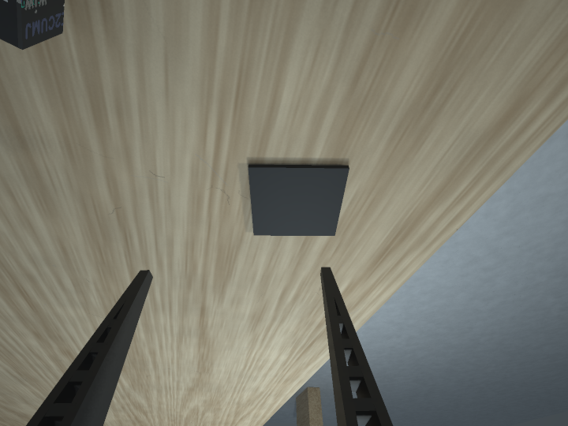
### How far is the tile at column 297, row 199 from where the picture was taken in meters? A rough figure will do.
~0.18 m.

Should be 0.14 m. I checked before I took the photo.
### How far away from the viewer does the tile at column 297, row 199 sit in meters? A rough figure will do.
0.14 m.

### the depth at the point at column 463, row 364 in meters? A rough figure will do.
~1.76 m.

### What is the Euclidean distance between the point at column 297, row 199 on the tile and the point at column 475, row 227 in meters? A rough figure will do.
~0.97 m.

